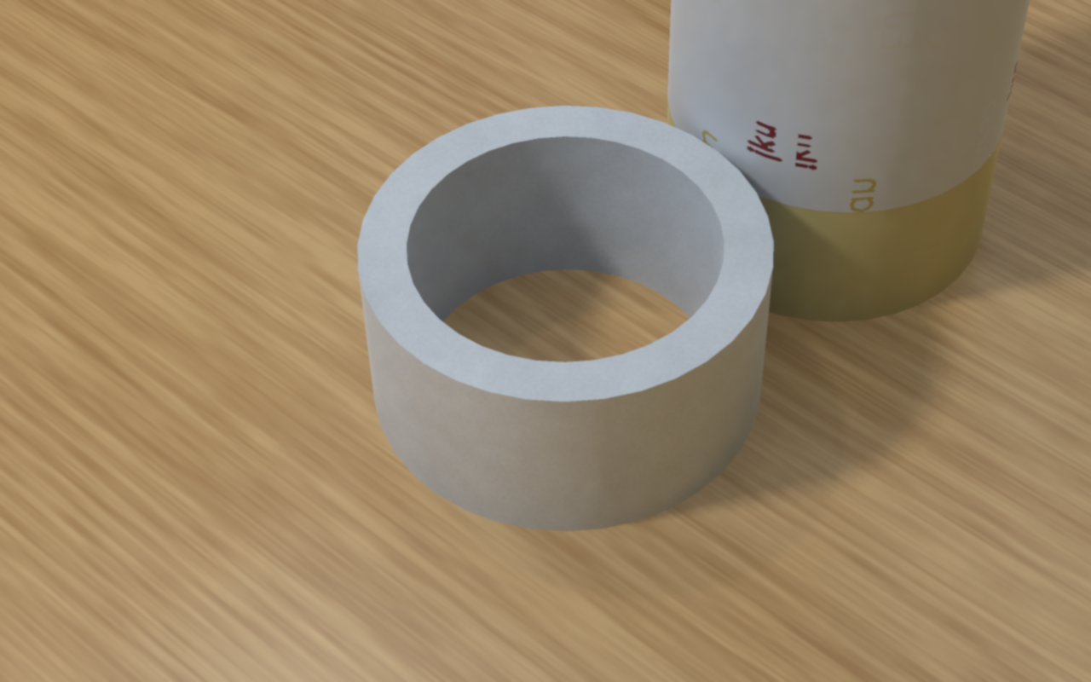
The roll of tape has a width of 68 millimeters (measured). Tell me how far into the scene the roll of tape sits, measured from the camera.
376 millimeters
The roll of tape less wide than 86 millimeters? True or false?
True
